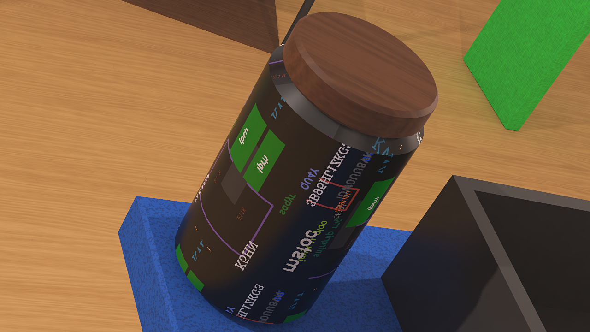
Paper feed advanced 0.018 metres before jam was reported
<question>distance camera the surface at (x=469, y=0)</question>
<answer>3.23 metres</answer>
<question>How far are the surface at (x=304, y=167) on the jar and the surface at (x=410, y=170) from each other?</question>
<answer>1.964 metres</answer>
